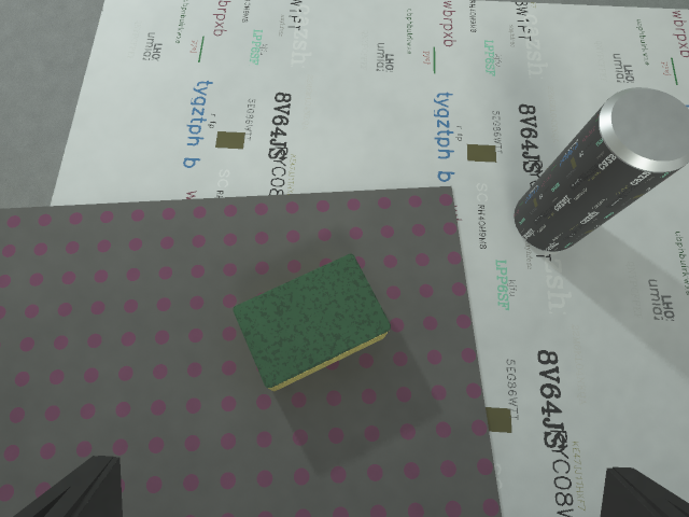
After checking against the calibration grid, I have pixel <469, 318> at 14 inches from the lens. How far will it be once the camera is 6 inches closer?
8 inches

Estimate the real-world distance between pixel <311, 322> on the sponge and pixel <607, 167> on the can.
Around 7.5 inches

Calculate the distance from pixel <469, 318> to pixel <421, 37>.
Around 10.1 inches

